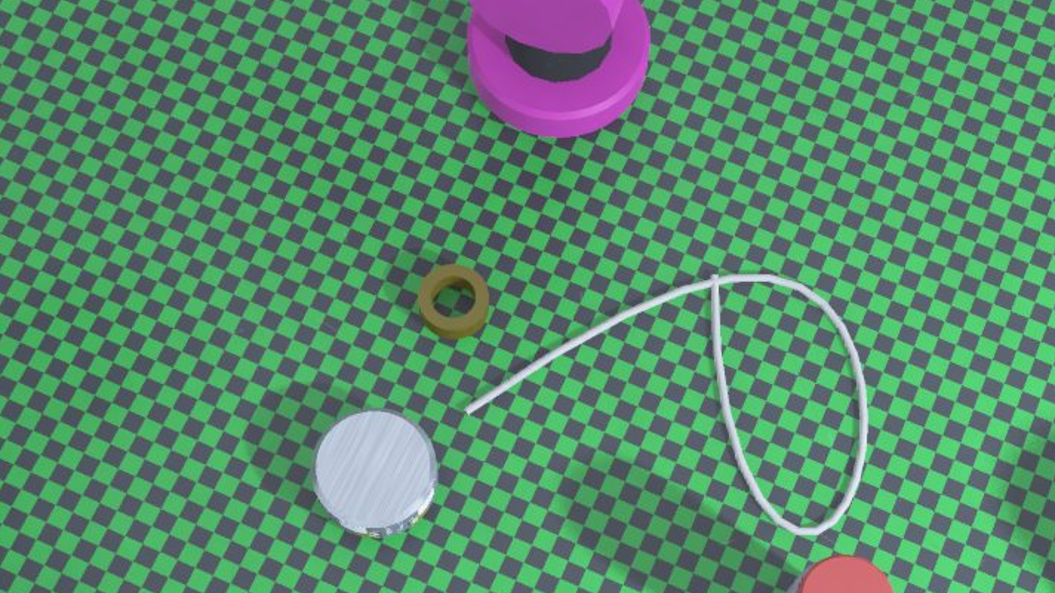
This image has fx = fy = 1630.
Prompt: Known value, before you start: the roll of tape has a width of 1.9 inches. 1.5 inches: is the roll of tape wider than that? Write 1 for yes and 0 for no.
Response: 1

